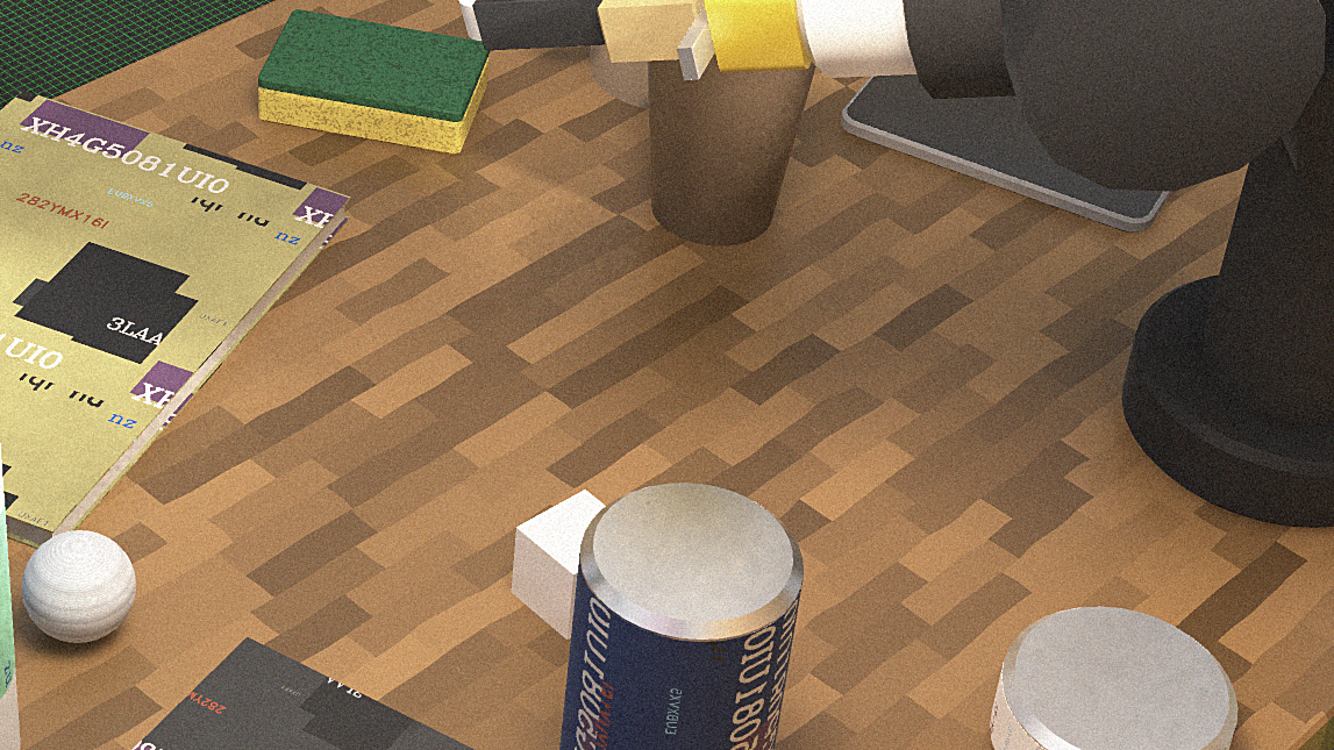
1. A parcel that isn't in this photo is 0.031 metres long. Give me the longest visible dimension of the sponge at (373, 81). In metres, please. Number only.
0.098
